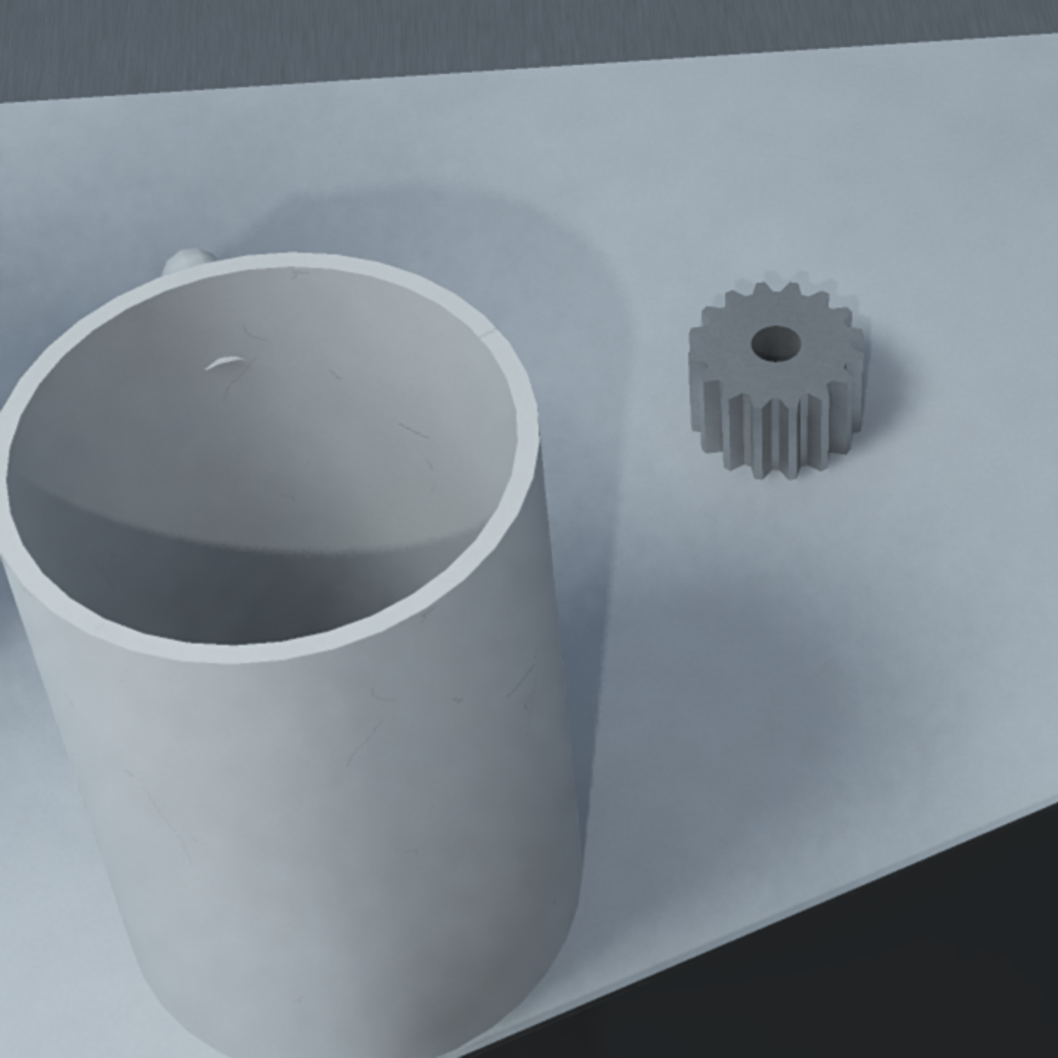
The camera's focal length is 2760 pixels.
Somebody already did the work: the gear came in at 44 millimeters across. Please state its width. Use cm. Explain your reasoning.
True size ≈ 4.4 cm (from the question)
There's nothing to calculate: the width is 4.4 cm.
